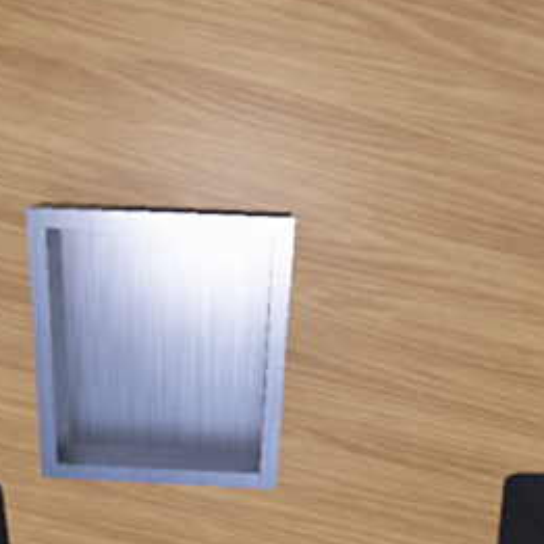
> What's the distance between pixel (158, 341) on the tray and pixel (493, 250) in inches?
6.3
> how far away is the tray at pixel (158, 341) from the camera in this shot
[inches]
12.4
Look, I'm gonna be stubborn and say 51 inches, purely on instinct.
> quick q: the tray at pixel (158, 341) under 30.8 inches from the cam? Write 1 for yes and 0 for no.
1
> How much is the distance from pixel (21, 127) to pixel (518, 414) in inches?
10.5
